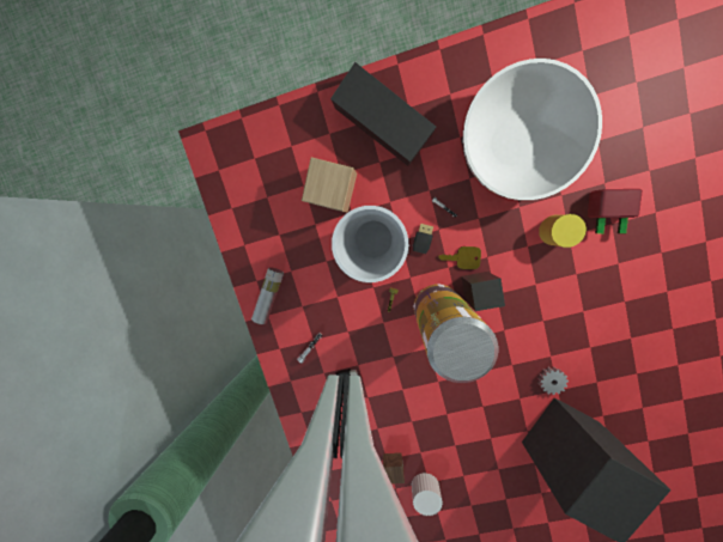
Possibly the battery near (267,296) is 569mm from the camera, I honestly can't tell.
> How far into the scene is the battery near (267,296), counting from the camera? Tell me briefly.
About 367mm.
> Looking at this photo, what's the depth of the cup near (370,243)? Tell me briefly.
Maybe 363mm.
